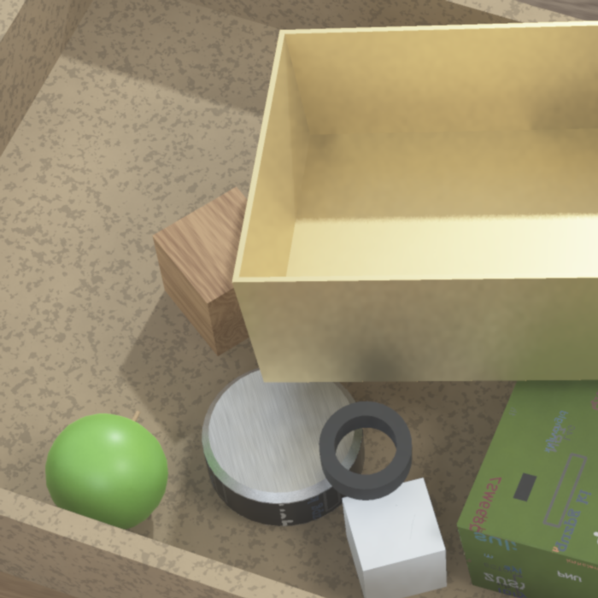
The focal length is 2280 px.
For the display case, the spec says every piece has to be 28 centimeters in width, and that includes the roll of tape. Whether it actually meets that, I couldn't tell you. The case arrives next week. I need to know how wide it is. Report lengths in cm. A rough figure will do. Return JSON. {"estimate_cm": 5}
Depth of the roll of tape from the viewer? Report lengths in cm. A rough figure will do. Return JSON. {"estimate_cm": 118}
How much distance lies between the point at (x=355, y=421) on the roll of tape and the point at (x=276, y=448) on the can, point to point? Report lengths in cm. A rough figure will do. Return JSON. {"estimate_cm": 5}
